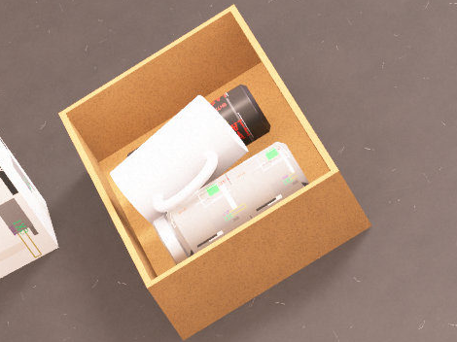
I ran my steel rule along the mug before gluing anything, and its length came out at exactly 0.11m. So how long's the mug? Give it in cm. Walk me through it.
Physical span = 11.0 cm, as given
There's nothing to calculate: the length is 11.0 cm.
